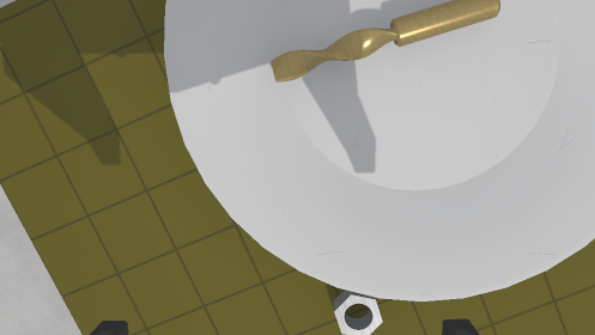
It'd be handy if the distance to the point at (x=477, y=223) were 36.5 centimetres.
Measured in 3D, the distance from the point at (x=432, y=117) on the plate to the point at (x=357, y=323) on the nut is 10 centimetres.
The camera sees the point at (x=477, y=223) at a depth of 18.7 centimetres.
